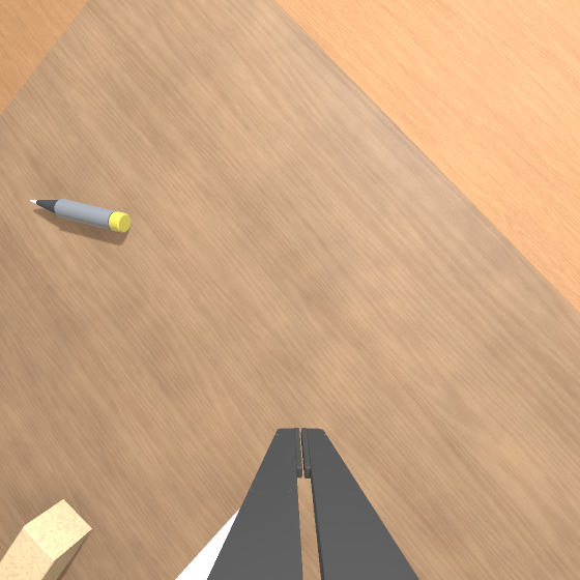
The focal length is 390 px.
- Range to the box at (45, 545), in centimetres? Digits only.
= 28.9
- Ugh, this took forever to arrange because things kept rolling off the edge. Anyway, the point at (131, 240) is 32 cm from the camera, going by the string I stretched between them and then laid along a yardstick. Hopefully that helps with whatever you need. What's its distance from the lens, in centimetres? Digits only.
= 32
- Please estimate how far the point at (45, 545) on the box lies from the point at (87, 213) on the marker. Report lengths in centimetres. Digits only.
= 26.3
